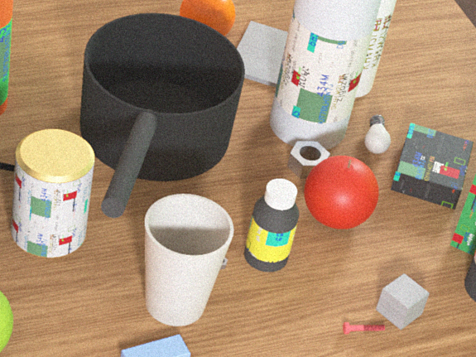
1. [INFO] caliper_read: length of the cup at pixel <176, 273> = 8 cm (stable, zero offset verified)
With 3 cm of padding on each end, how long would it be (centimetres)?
14 cm
